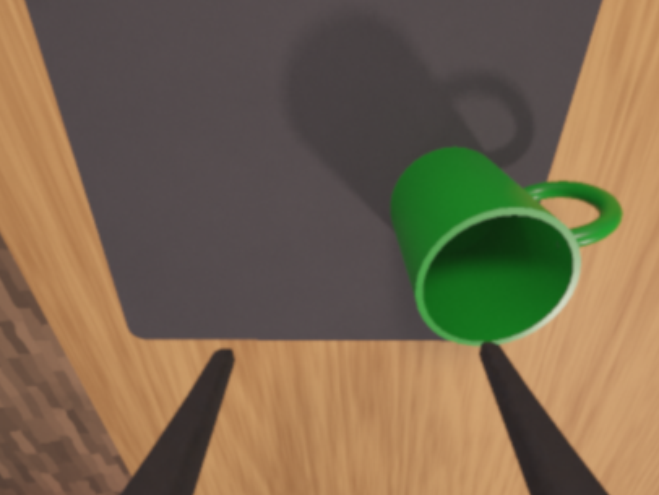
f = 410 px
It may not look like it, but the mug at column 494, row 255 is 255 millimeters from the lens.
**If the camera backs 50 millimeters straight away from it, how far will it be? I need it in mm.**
It works out to 305 millimeters.

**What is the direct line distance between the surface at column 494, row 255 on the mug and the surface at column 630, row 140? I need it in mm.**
I get 112 millimeters.

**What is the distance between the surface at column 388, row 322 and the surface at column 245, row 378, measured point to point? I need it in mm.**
Straight line: 135 millimeters.

